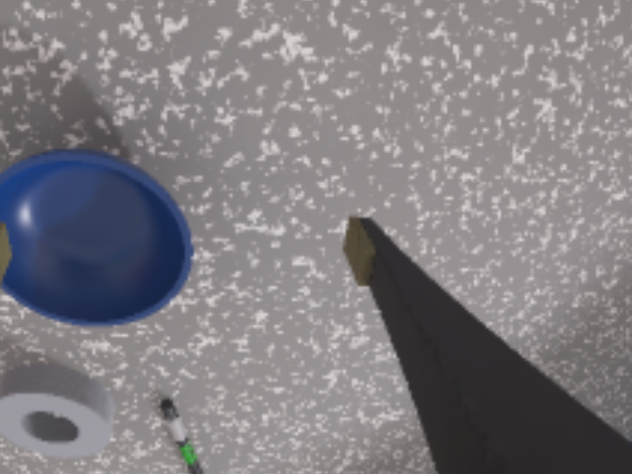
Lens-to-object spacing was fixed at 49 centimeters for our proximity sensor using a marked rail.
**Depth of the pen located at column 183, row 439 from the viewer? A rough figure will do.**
About 30 centimeters.

